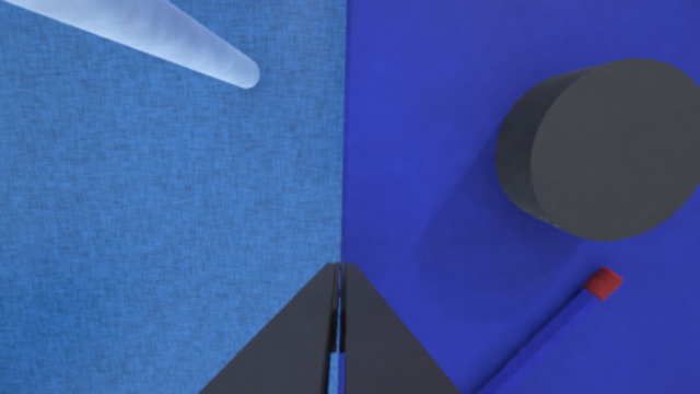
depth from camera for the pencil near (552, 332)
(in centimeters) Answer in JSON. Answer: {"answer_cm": 14.3}
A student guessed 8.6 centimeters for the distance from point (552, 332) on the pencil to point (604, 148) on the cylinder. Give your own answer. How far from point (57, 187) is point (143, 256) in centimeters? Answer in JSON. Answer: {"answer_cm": 35.3}
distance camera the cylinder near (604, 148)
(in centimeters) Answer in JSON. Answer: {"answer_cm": 10.7}
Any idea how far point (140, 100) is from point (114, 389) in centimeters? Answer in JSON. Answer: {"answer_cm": 110.8}
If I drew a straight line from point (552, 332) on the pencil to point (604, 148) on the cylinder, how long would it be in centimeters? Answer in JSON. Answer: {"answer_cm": 8.5}
